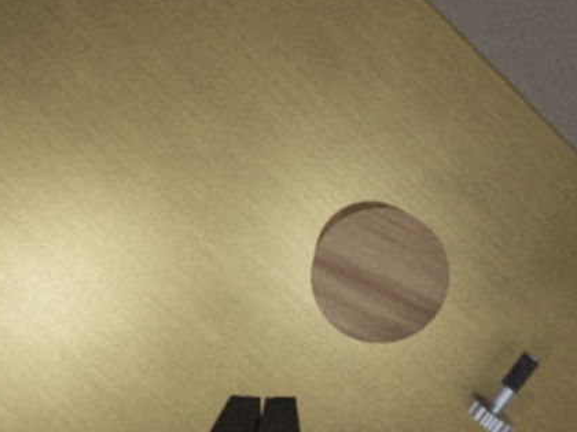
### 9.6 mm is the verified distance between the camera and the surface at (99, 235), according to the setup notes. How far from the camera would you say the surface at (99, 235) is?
About 192 mm, going by the photo. Is 9.6 mm a typo?

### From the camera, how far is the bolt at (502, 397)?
About 169 mm

